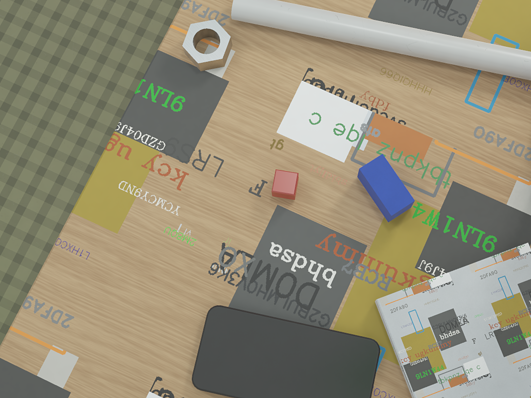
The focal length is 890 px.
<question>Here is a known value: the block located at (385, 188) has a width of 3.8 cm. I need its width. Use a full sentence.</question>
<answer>The true width of the block located at (385, 188) is 3.8 cm.</answer>
